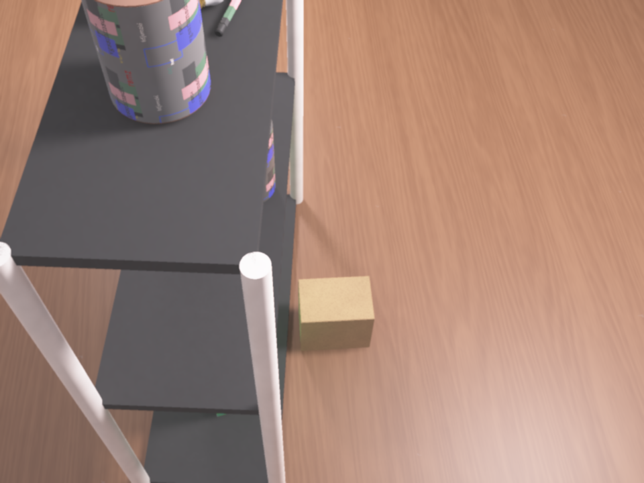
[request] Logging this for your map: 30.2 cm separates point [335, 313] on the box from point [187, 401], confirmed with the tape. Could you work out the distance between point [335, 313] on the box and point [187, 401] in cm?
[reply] 30.2cm
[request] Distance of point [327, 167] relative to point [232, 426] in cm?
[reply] Approximately 45.8cm
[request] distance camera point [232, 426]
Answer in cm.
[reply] Approximately 91.8cm
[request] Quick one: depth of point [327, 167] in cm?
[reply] Approximately 117.7cm
